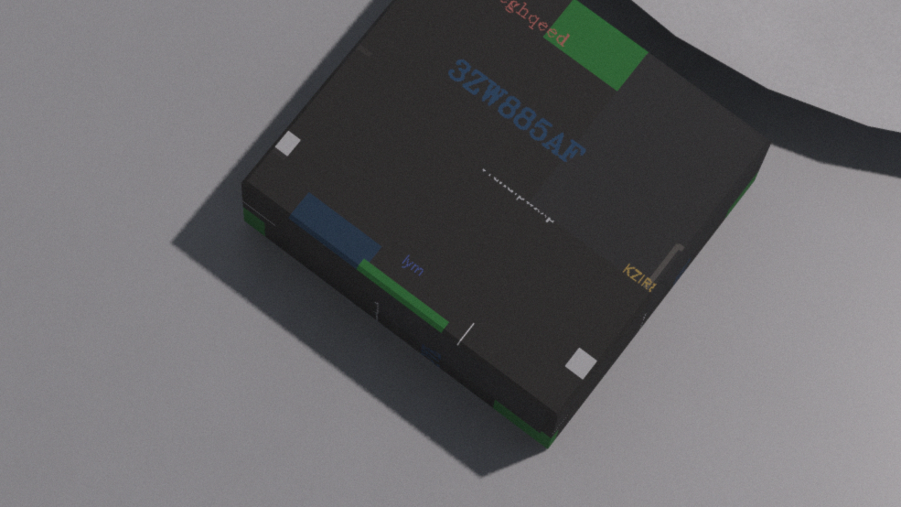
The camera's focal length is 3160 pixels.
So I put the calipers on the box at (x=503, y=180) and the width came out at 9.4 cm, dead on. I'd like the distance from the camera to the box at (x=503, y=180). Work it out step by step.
Real size = 9.4 cm (given)
Opposite edges: (345, 58), (663, 298)
Size in pixels = sqrt((663 - 345)^2 + (298 - 58)^2) = 398 px
Depth = focal length * real size / size in pixels = 3160 * 9.4 / 398 = 74.6 cm
